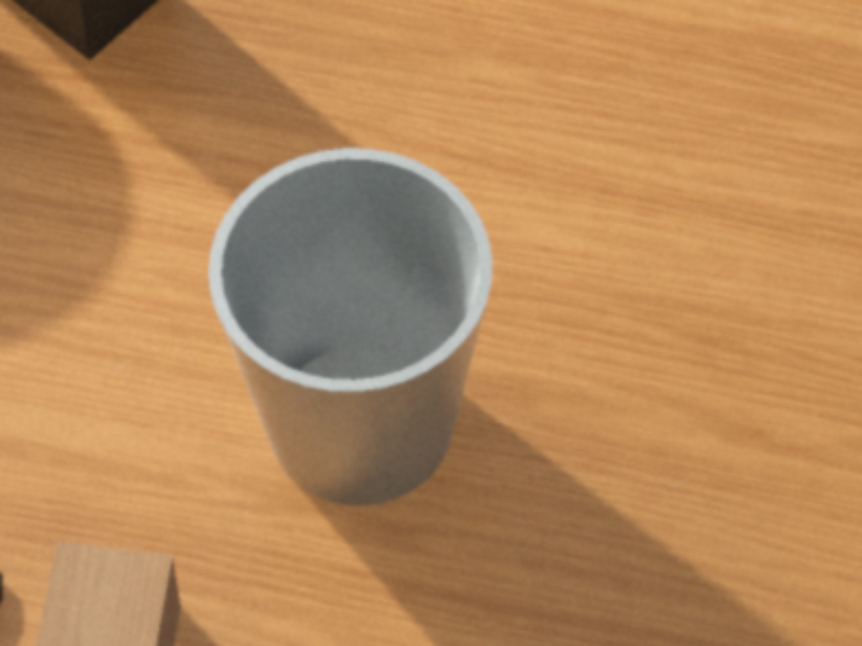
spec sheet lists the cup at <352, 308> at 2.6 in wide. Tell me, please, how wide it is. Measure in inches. 2.6
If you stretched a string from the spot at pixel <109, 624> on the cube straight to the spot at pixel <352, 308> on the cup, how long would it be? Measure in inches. 4.5
